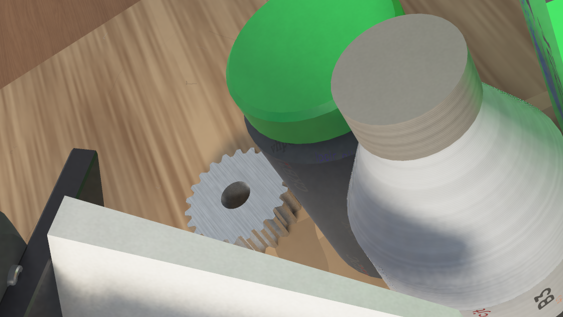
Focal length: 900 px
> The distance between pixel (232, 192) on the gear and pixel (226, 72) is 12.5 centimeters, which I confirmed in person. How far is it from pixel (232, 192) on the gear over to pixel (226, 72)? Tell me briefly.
12.5 centimeters
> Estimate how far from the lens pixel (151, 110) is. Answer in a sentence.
That's 53.7 centimeters.
